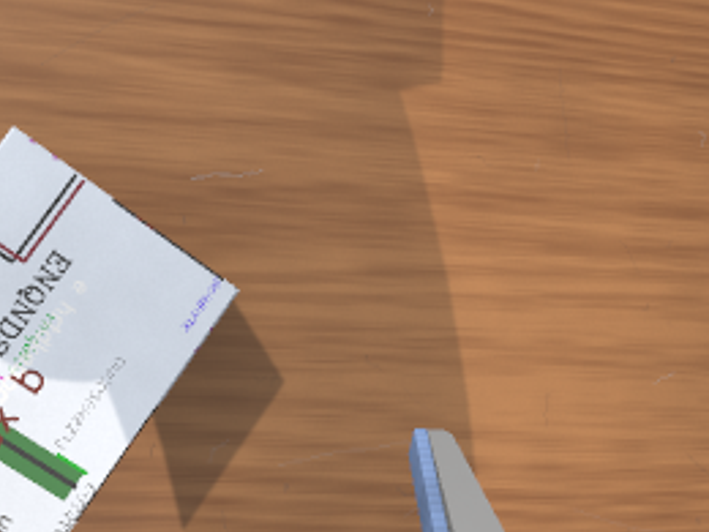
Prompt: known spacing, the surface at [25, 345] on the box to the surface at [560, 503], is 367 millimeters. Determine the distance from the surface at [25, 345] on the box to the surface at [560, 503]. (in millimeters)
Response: 367

